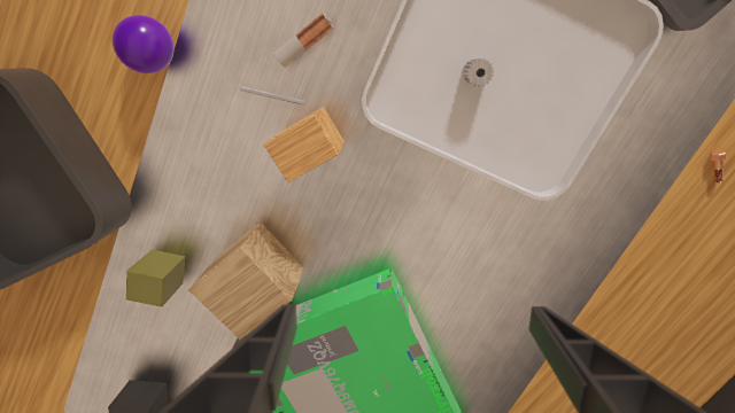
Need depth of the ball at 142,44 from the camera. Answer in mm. Approximately 331 millimeters.
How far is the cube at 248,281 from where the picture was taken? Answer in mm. Approximately 368 millimeters.
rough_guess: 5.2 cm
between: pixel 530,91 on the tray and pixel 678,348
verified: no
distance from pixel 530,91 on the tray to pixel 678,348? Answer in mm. Approximately 297 millimeters.
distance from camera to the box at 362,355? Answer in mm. Approximately 414 millimeters.
